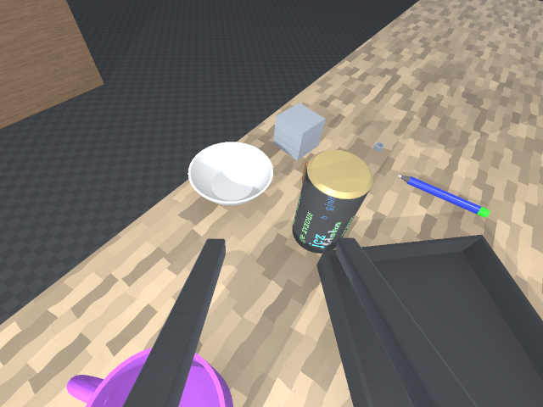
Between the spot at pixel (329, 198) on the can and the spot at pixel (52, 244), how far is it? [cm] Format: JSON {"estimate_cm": 126.5}
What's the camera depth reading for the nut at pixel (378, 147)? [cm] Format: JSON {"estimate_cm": 46.2}
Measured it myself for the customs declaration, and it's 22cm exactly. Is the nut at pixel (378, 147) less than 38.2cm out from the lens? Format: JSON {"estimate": true}
